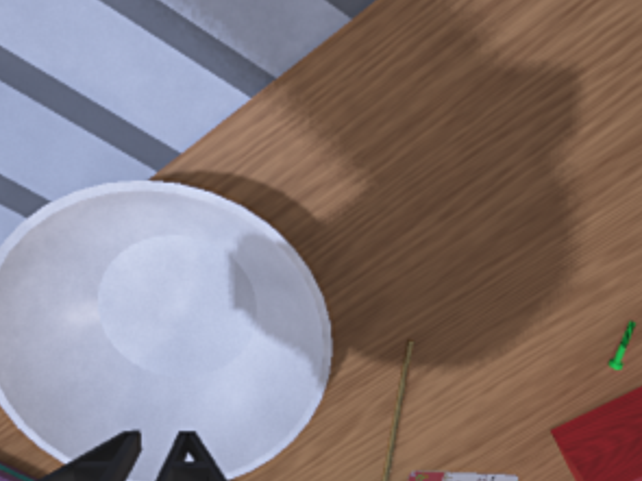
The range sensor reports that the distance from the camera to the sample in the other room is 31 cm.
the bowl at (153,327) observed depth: 22 cm
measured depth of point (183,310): 21.9 cm
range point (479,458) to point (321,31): 20 cm
